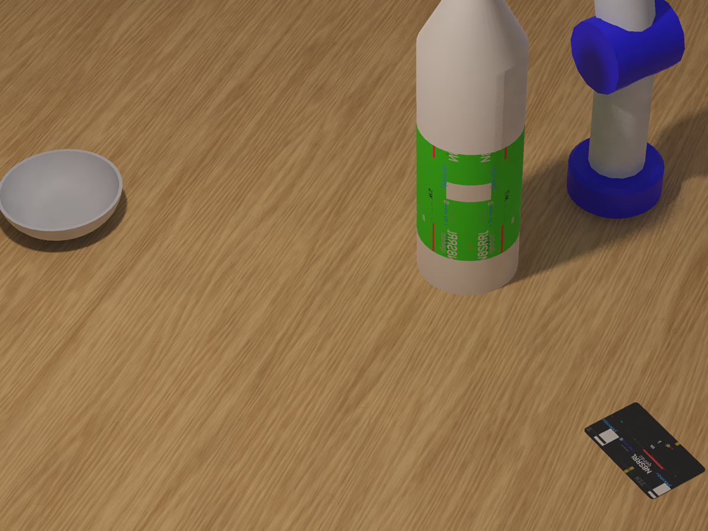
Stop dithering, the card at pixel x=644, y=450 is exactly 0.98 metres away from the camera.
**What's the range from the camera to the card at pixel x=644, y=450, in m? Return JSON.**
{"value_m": 0.98}

